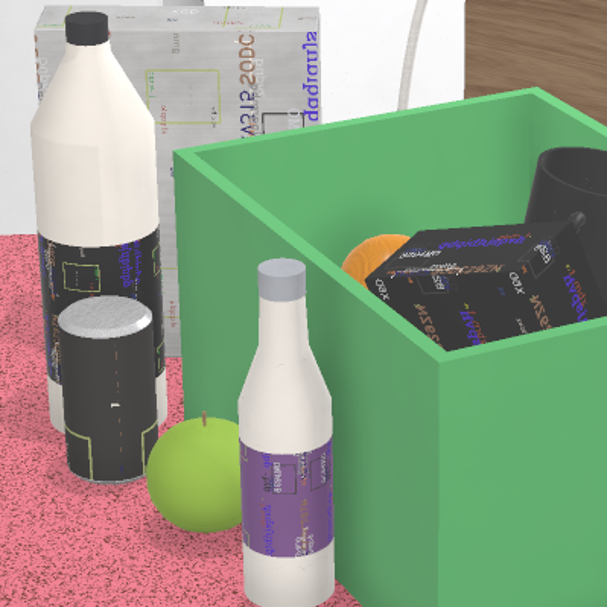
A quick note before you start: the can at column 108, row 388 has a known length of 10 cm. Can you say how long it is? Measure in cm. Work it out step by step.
Physical span ~ 10.0 cm (your figure)
There's nothing to calculate: the length is 10.0 cm.
